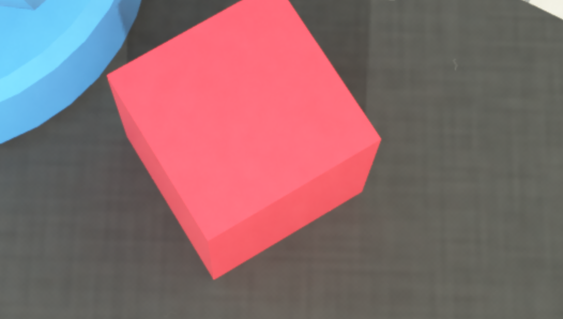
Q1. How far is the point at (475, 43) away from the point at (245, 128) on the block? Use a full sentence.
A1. In the real scene, the point at (245, 128) on the block and the point at (475, 43) are separated by 9.3 cm, point to point.

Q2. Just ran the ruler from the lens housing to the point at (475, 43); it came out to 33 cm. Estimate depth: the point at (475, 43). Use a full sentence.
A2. The scene depth at the point at (475, 43) is 33 cm.

